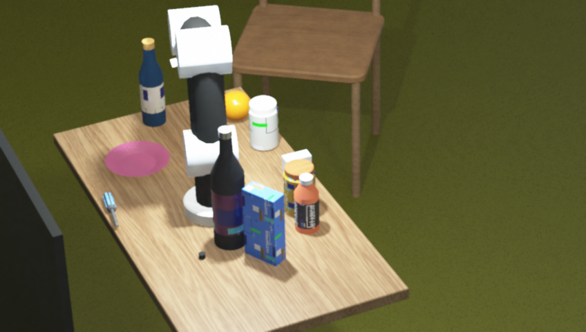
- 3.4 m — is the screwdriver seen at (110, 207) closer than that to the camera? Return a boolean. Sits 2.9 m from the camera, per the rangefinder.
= true
